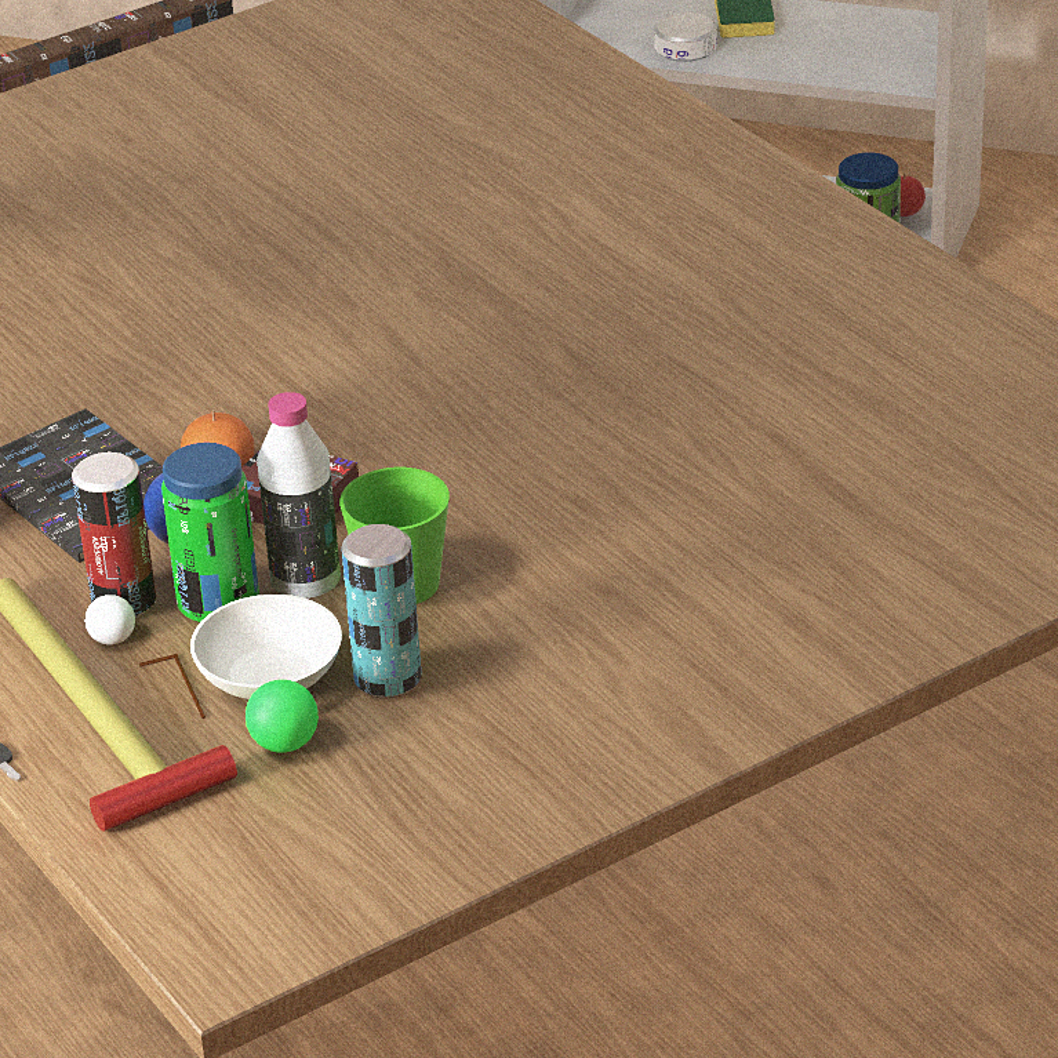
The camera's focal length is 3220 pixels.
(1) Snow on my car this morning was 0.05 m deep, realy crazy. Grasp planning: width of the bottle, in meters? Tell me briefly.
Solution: The bottle has a width of 0.06 m.
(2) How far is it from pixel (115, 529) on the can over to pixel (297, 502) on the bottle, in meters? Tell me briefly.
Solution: Pixel (115, 529) on the can and pixel (297, 502) on the bottle are 0.15 m apart.
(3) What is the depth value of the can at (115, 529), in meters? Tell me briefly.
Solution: The z-distance from the camera to the can at (115, 529) is 2.55 m.
